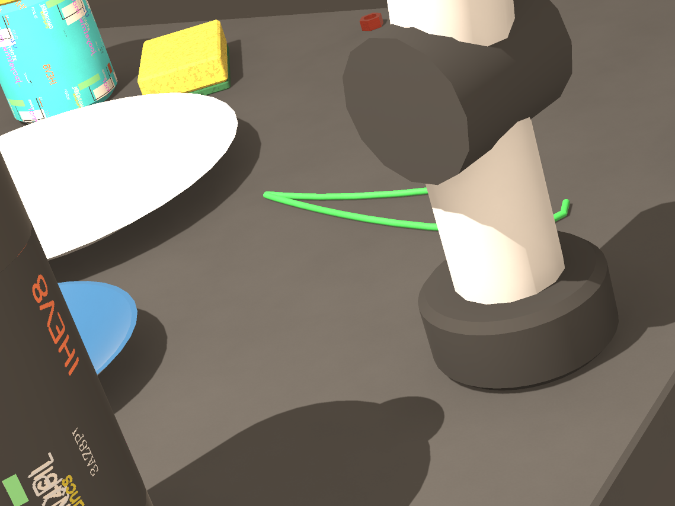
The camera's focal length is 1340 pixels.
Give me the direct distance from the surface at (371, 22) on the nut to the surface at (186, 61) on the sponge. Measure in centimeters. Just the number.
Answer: 14.8
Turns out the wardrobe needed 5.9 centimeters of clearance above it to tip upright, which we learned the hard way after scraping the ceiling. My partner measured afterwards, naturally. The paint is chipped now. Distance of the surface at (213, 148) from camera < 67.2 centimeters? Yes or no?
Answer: No.
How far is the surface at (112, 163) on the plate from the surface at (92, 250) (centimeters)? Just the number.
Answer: 13
